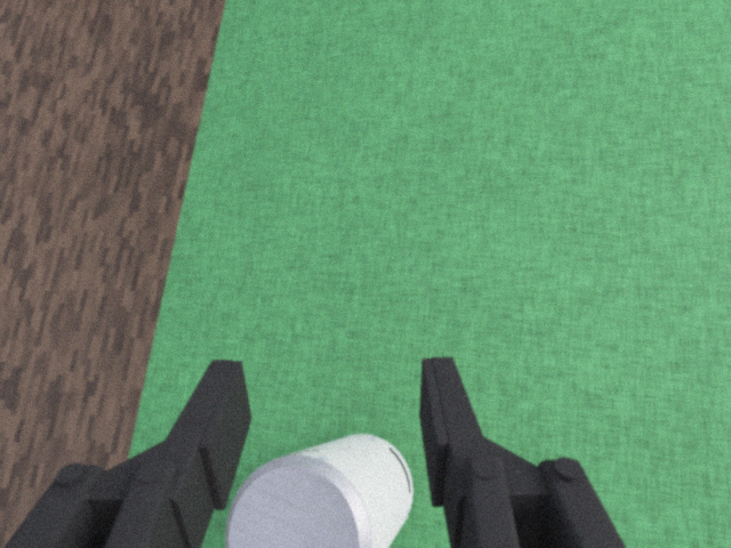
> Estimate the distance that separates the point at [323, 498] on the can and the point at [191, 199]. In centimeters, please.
That's roughly 29 cm.
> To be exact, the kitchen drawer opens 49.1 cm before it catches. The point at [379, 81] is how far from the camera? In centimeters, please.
It's about 38 cm away.
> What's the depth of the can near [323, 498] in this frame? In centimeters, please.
Its depth is about 19.3 cm.
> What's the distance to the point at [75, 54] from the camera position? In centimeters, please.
It's 162.1 cm away.
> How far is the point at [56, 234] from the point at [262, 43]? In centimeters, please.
Somewhere around 134.1 cm.
